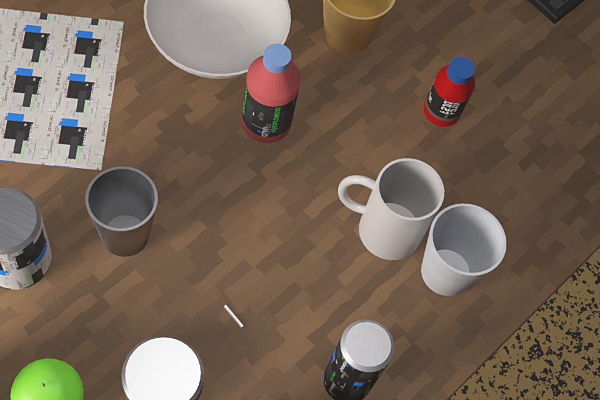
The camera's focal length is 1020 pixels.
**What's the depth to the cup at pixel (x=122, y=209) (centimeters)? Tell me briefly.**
I'd say 114.6cm.

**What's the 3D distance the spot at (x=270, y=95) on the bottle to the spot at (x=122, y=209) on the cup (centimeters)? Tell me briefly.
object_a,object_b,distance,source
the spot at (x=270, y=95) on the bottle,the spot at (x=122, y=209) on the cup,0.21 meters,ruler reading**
It comes to 21cm.

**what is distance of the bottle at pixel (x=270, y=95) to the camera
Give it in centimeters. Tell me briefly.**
Depth: 112.7cm.

